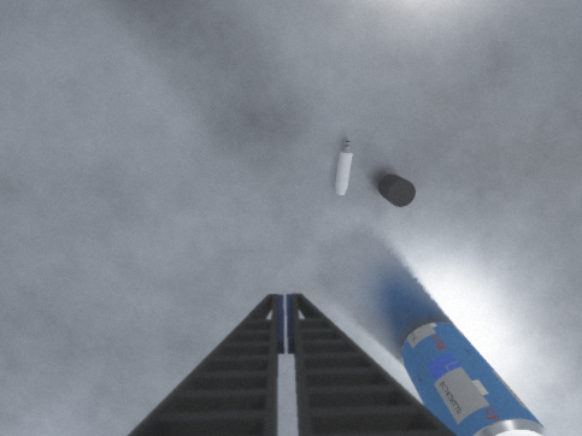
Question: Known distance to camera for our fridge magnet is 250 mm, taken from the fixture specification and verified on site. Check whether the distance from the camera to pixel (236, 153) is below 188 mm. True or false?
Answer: False

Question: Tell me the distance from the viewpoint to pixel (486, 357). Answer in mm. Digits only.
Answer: 365

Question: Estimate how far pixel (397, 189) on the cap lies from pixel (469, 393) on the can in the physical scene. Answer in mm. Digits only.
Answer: 159

